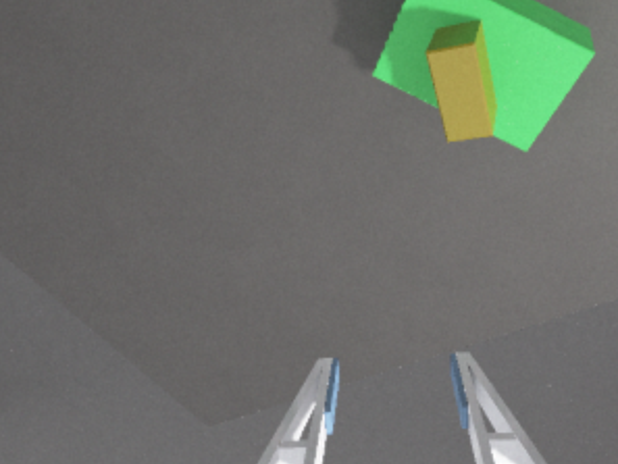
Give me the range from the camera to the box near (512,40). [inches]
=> 12
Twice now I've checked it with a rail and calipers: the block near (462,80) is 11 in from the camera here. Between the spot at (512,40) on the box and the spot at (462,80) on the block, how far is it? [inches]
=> 2
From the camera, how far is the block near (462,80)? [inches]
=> 11
